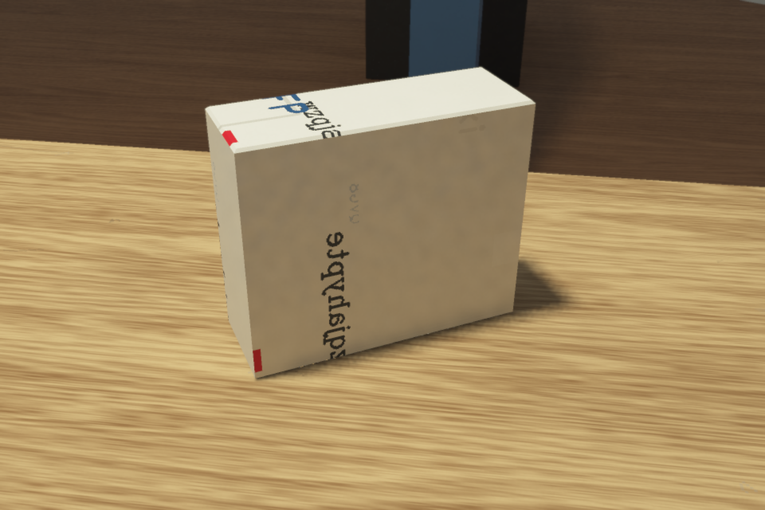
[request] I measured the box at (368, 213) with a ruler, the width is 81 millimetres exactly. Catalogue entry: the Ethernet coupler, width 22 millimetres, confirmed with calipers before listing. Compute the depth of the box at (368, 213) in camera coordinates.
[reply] 207 millimetres
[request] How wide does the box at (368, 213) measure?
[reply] 81 millimetres
